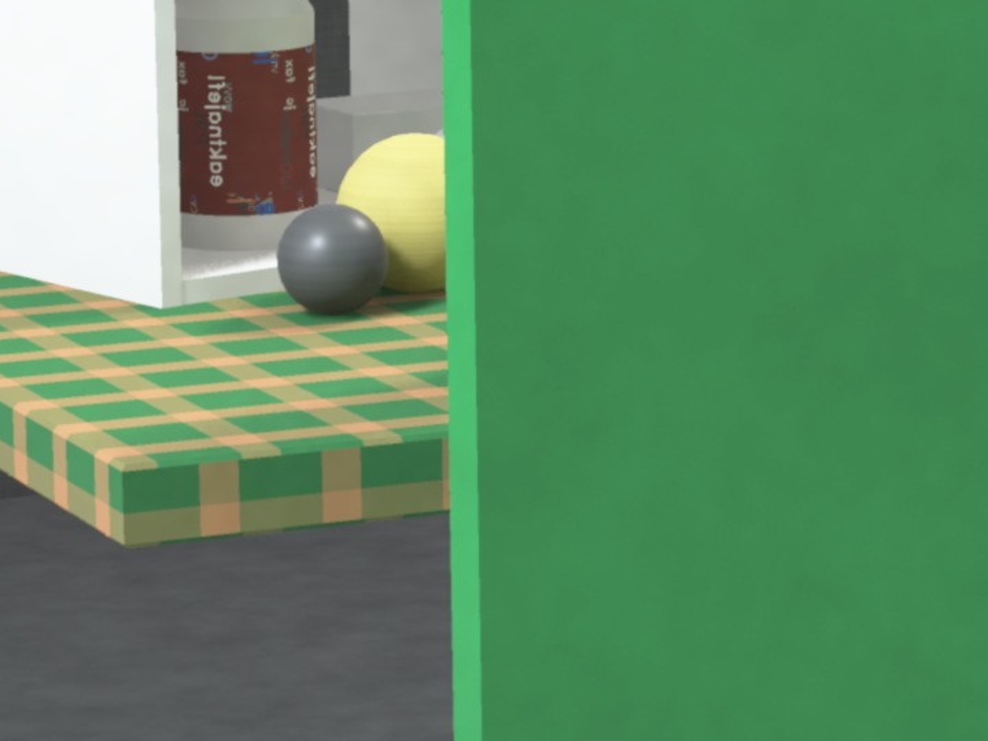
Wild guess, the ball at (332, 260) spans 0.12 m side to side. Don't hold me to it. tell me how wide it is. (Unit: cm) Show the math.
Depth ≈ 190.0 cm
Endpoints: (277, 259), (387, 259)
Size in pixels = 387 - 277 = 110 px
Focal length ≈ 4750 px
Actual size = depth · size in pixels / focal length = 190.0 · 110 / 4750 = 4.4 cm
